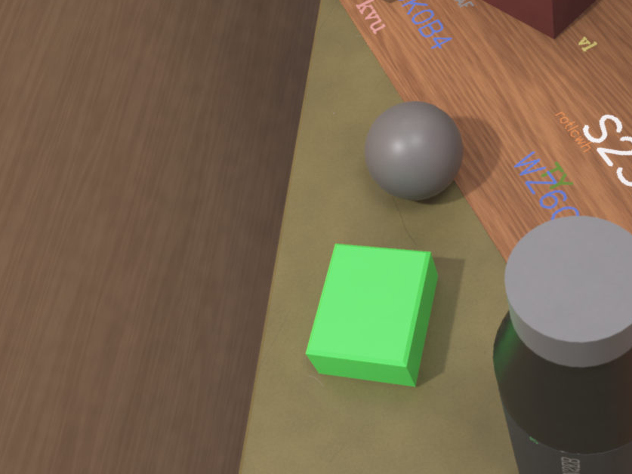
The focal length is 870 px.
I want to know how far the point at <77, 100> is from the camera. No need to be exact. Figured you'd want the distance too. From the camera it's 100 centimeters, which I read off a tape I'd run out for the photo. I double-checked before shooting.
100 centimeters
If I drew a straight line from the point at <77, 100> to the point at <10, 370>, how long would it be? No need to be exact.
32 centimeters
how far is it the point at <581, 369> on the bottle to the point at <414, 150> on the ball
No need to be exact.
19 centimeters
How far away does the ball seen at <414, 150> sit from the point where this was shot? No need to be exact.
40 centimeters
